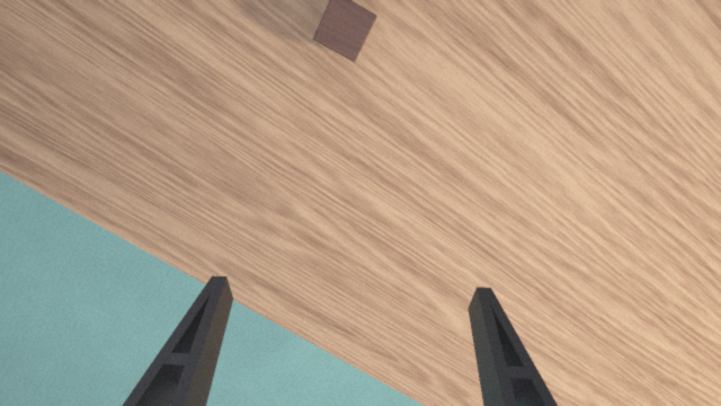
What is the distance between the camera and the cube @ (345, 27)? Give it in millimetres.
246 millimeters.
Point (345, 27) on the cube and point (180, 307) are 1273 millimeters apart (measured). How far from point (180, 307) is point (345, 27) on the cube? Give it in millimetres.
1273 millimeters.
